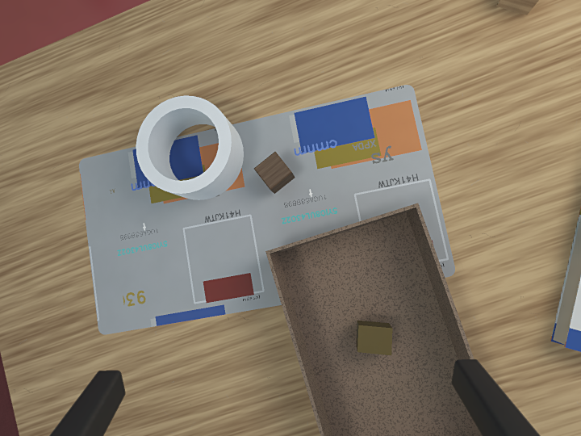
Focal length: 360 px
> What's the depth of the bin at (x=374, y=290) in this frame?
I'd say 0.372 m.
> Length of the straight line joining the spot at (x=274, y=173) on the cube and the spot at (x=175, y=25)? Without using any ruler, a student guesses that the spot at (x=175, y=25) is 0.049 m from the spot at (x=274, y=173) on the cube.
About 0.232 m.
